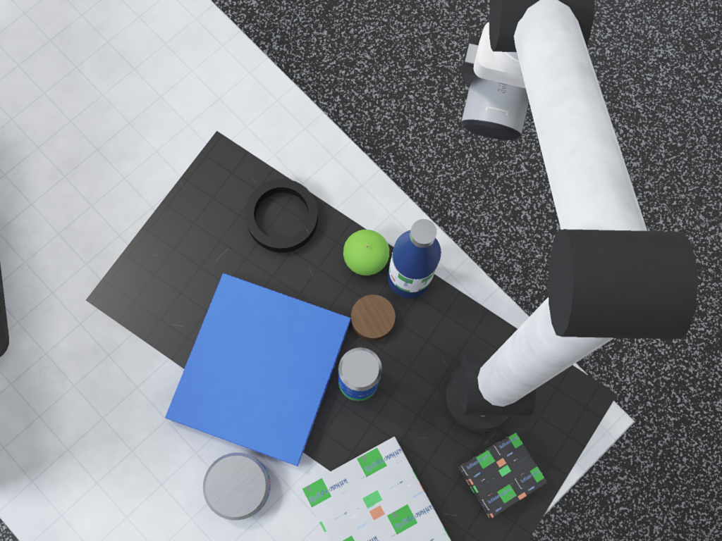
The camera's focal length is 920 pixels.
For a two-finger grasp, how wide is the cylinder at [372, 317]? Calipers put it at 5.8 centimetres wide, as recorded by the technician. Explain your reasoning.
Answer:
Real size ≈ 5.8 cm (given)
There's nothing to calculate: the width is 5.8 cm.
